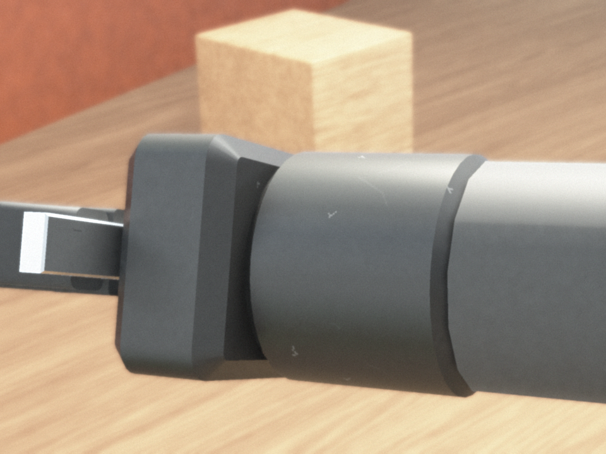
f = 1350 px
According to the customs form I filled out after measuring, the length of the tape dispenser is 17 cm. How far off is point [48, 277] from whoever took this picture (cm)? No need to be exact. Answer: 28 cm.
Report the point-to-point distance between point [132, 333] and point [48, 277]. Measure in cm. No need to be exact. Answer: 2 cm.
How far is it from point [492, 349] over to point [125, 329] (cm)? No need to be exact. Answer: 8 cm.
